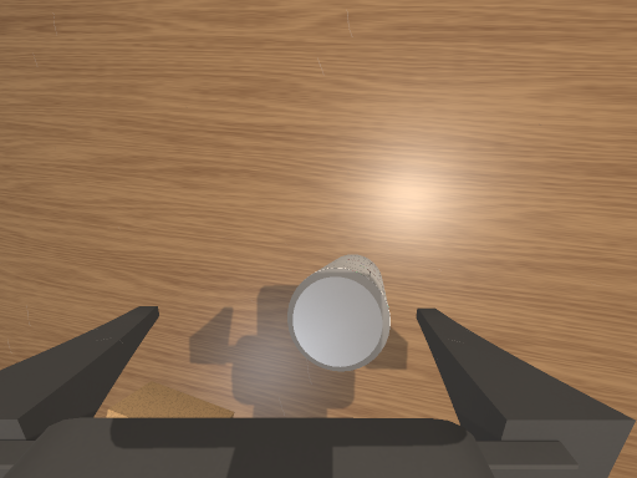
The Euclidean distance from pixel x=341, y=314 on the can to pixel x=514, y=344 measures 19.7cm.
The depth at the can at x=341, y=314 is 15.4cm.
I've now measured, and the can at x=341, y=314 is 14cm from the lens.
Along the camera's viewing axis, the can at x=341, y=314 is 14cm out.
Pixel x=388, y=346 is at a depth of 25.6cm.
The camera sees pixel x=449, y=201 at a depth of 24.7cm.
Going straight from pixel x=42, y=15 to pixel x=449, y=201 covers 43.7cm.
